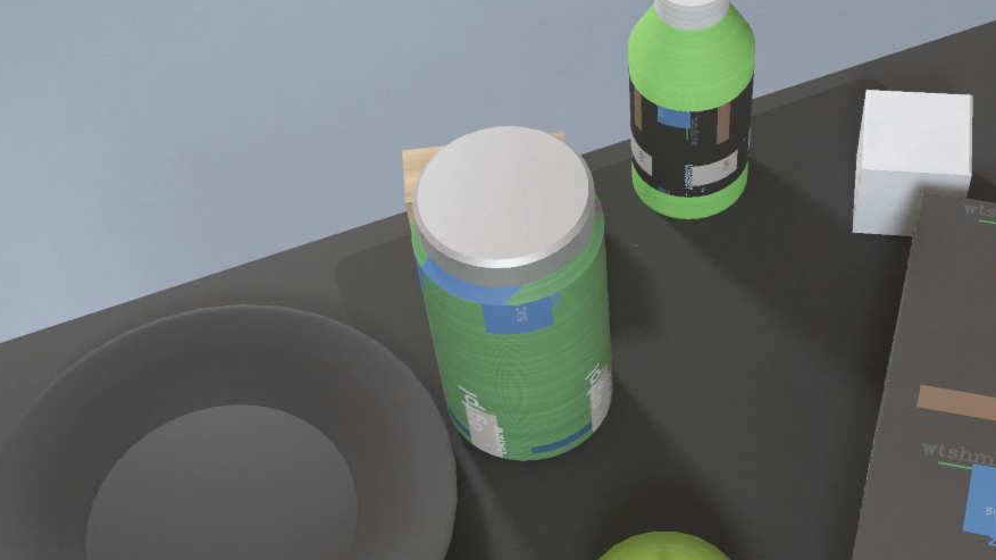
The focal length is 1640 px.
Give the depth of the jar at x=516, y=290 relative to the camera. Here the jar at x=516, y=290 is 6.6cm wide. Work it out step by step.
Actual span = 6.6 cm (as stated)
Endpoints: (424, 298), (606, 288)
Span in pixels = sqrt((606 - 424)**2 + (298 - 288)**2) = 182 px
Distance from the camera = focal length * actual span / span in pixels = 1640 * 6.6 / 182 = 59.5 cm
